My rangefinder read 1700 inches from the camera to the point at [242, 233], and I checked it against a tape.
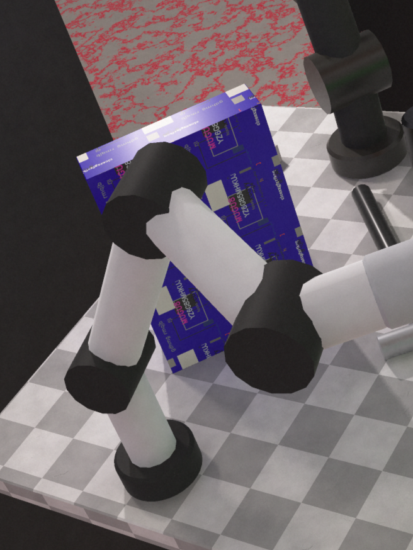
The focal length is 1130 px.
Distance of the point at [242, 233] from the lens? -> It looks closer to 47.7 inches, so I'd double-check that 1700 inches.
